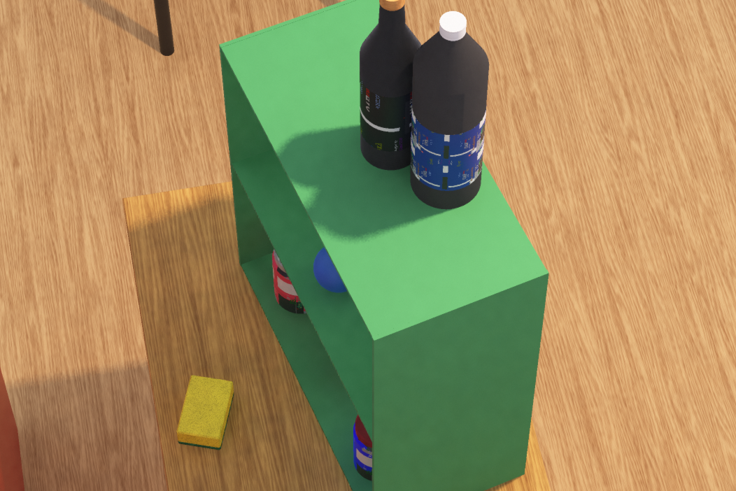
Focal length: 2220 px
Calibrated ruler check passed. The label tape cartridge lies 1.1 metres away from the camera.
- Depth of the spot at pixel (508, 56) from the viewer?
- 4.37 metres
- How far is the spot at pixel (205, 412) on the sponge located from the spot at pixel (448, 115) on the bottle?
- 0.76 metres
